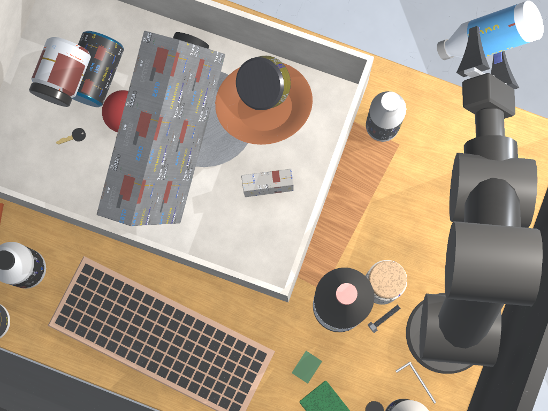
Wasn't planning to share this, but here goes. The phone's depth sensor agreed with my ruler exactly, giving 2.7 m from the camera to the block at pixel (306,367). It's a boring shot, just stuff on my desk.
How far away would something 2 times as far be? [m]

5.4

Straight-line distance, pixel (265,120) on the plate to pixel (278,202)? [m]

0.22

